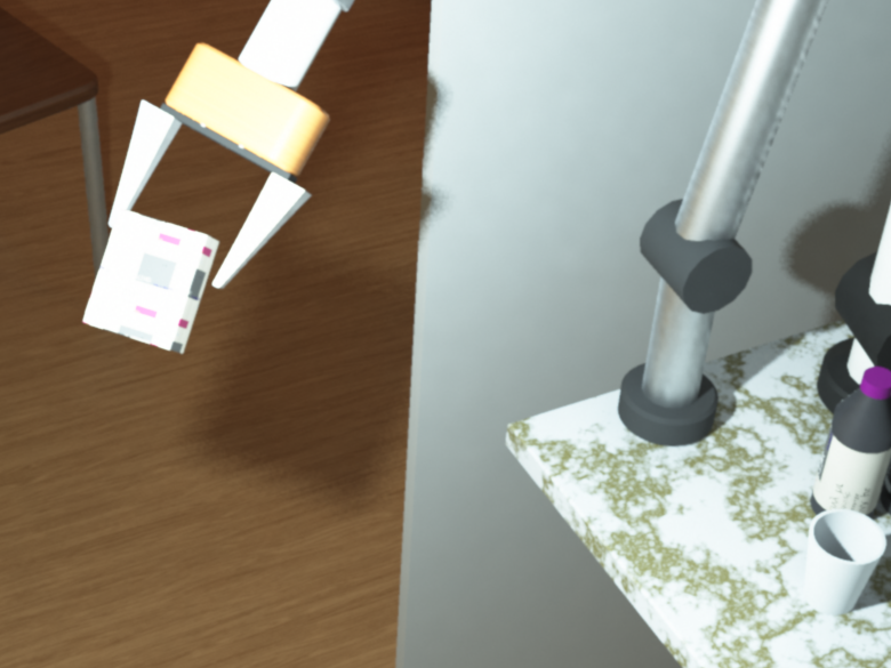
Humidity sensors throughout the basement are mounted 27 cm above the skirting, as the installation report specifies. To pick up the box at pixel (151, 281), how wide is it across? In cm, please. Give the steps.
Distance: about 126.2 cm
Edges: (102, 264), (200, 296)
Span in pixels = sqrt((200 - 102)^2 + (296 - 264)^2) = 103 px
Focal length: about 1700 px
Real span = distance * span in pixels / focal length = 126.2 * 103 / 1700 = 7.6 cm
